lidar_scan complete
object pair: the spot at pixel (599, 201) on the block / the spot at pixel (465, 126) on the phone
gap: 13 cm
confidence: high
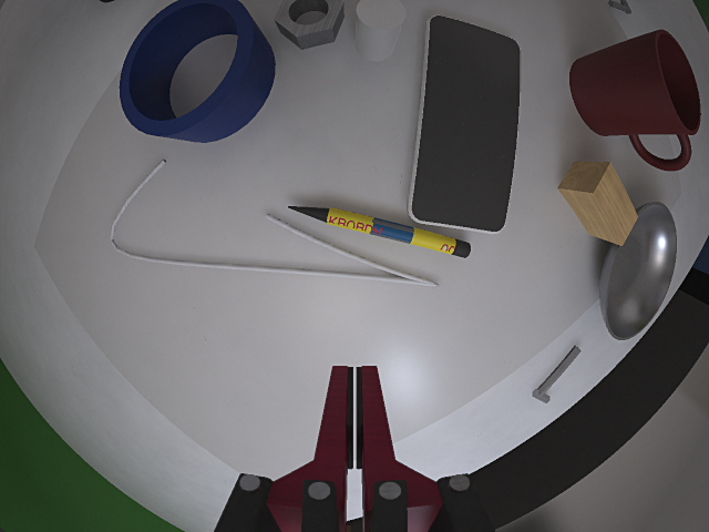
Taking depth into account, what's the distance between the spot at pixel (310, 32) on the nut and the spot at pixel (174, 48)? 12 cm
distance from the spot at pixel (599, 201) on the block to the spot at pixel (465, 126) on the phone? 13 cm
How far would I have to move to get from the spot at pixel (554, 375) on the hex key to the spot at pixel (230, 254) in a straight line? 39 cm
